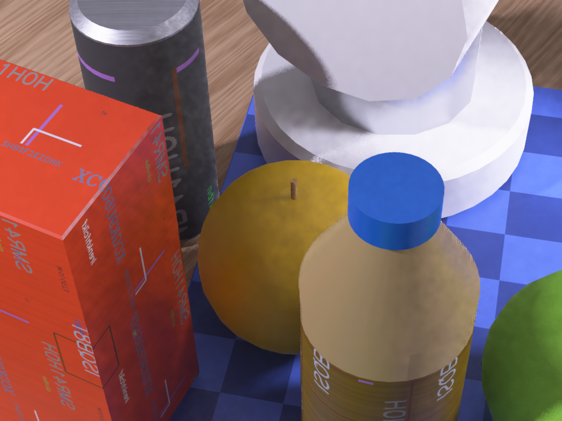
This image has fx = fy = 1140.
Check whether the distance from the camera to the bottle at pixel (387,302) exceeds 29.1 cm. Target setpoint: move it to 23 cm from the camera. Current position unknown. yep
